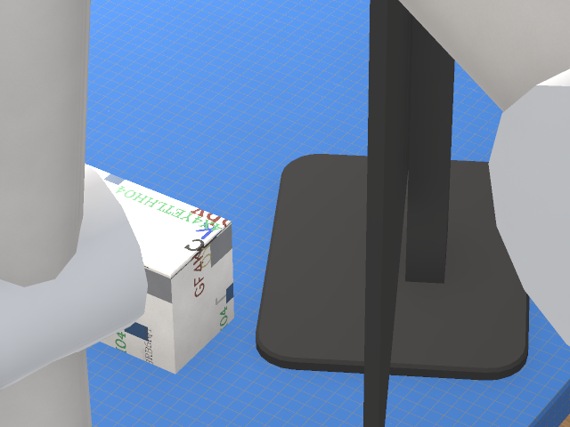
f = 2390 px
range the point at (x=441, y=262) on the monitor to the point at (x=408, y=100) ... 12cm.
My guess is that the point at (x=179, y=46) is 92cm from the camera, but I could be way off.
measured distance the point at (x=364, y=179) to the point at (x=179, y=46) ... 22cm.
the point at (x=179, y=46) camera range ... 177cm.
